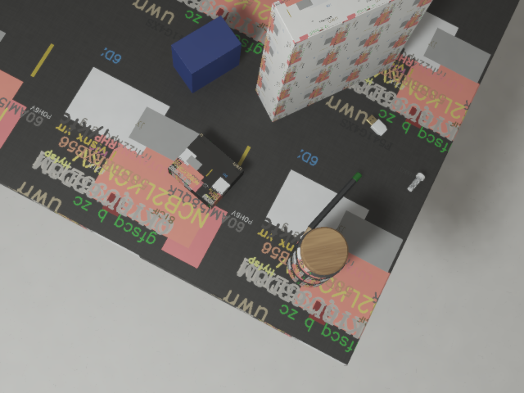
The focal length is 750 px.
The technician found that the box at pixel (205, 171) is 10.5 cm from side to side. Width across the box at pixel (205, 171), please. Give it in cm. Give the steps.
Physical size ≈ 10.5 cm, as given
So the width is 10.5 cm.
